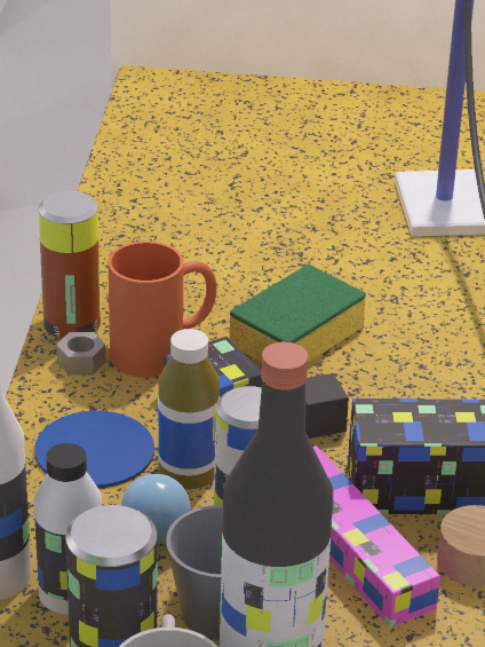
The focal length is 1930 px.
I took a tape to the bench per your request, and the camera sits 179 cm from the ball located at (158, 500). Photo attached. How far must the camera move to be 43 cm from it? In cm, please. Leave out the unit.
136
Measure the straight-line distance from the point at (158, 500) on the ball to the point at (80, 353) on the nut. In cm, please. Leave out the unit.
30
